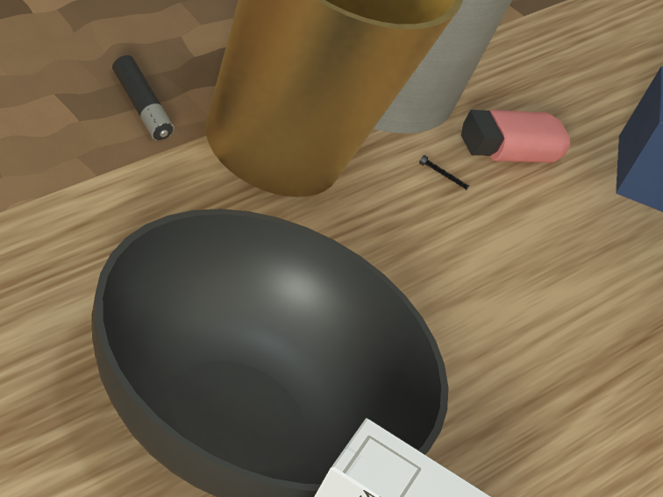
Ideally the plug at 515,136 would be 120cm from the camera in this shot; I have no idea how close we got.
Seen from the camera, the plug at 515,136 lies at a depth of 100.8cm.
